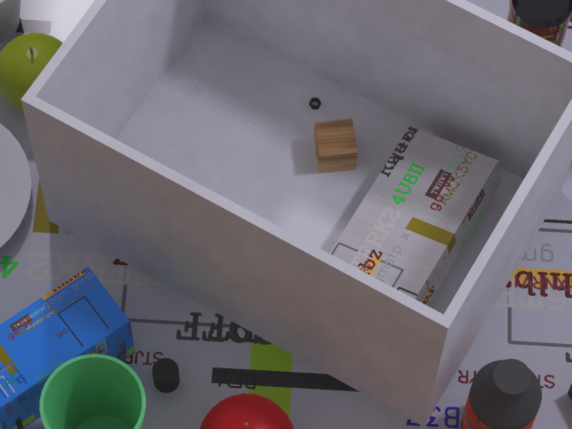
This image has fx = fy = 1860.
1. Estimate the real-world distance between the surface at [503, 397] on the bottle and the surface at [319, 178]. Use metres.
0.3
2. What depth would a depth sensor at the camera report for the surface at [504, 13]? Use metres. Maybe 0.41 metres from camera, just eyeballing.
1.75
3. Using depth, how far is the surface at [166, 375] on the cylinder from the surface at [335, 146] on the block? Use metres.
0.26
